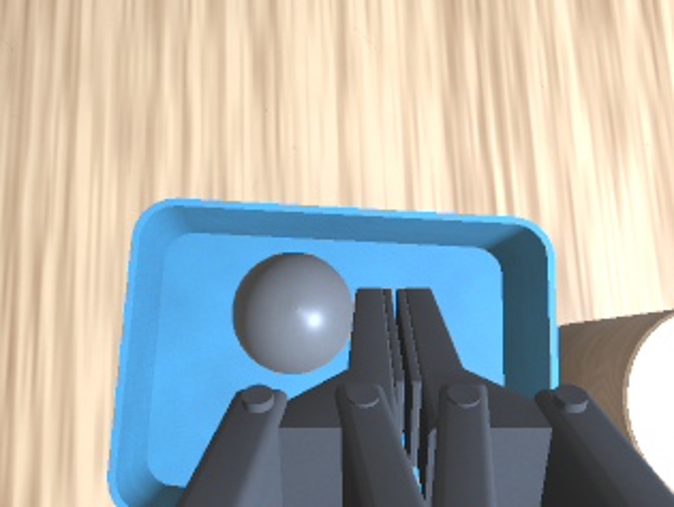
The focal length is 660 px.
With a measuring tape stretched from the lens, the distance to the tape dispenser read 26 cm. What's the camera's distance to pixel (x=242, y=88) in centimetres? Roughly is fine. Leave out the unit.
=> 27
